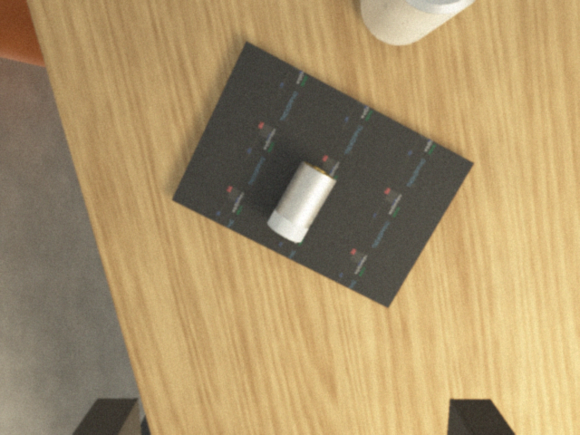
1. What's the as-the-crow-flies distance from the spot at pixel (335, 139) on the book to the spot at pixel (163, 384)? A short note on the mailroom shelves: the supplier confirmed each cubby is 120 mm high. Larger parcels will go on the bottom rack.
291 mm.
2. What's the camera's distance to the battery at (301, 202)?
382 mm.
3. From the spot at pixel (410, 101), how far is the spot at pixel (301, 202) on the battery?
132 mm.
